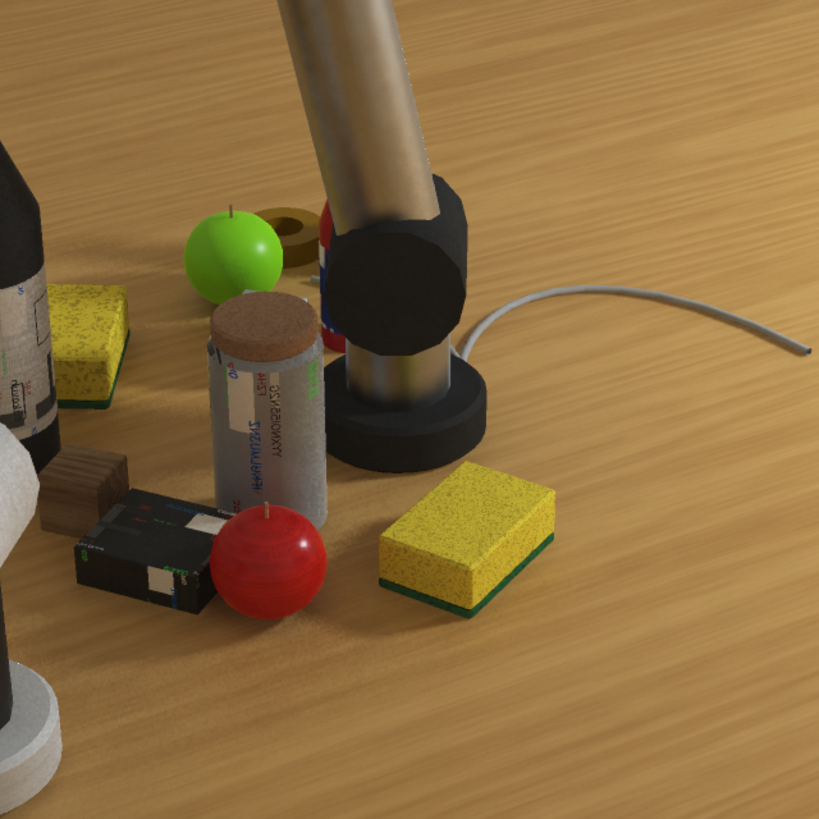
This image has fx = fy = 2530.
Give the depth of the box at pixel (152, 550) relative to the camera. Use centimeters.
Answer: 153 centimeters
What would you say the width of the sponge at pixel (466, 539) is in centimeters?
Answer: 8 centimeters
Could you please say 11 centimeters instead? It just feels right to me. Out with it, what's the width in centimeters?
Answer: 8 centimeters
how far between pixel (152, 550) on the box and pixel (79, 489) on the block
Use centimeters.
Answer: 7 centimeters
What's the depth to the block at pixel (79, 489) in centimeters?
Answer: 157 centimeters
